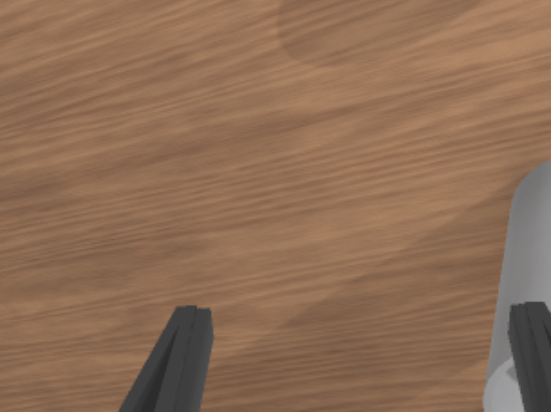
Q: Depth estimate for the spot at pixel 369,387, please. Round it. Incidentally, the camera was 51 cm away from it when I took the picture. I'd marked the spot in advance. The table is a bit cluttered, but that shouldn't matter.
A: 51 cm.
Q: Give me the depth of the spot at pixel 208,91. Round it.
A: The depth is 41 cm.
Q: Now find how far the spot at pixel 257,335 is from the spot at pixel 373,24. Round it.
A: 21 cm
